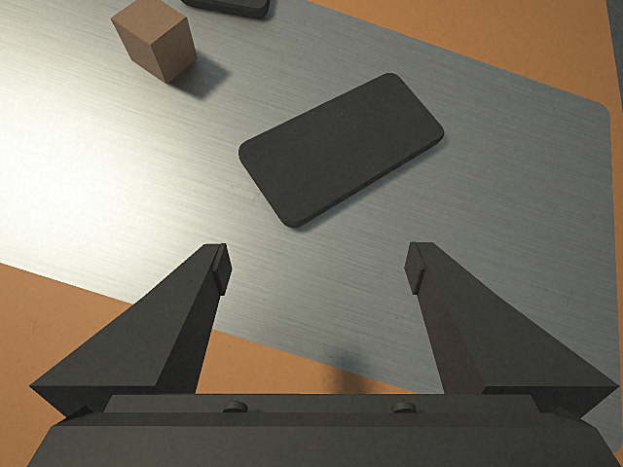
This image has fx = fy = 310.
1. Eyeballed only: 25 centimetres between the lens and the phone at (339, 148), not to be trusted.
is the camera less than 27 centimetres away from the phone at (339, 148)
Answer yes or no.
yes
